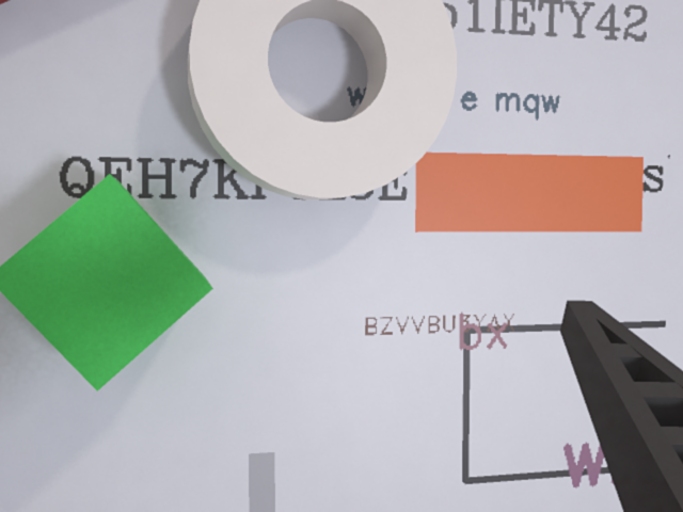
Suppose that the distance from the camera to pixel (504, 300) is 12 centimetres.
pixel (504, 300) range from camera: 12 centimetres.
